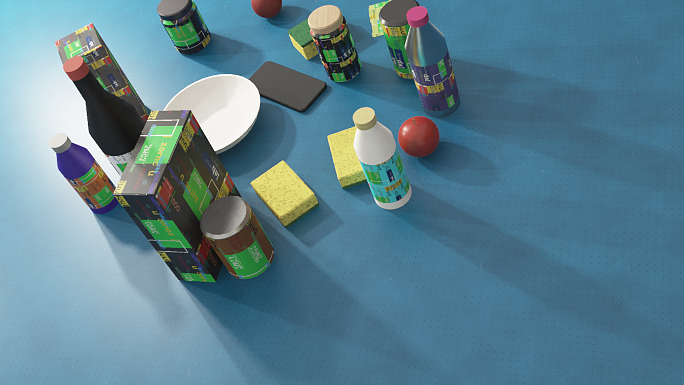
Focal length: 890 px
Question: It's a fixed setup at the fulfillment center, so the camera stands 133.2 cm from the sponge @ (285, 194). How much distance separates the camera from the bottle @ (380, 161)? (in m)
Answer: 1.215 m

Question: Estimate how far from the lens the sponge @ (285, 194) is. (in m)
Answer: 1.332 m

